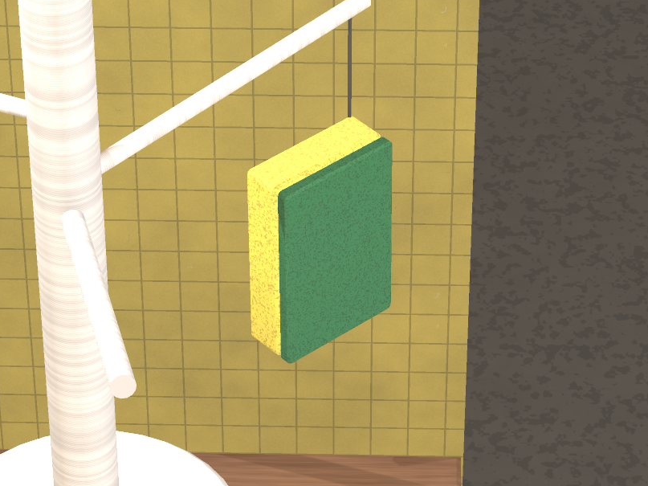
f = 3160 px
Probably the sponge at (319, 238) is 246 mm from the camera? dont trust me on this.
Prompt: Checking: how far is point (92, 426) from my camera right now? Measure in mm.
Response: 1245 mm

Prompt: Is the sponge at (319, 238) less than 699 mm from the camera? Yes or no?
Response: no

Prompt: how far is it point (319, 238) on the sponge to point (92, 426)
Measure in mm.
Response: 119 mm

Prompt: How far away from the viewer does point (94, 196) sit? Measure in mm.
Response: 1179 mm

